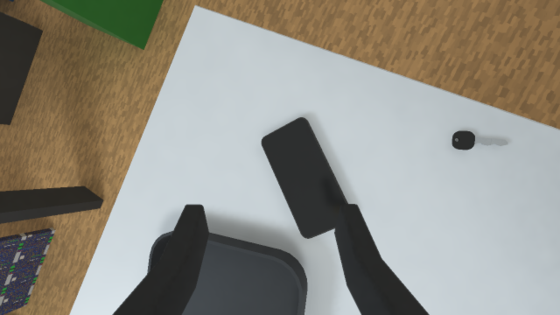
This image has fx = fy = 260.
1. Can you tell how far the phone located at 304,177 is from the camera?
32.2 centimetres
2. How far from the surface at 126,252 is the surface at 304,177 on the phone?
31.7 centimetres
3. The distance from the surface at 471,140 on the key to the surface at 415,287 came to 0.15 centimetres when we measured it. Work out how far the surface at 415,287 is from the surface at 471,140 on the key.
That 0.15 centimetres doesn't fit this picture. I'd estimate 17.1 centimetres.
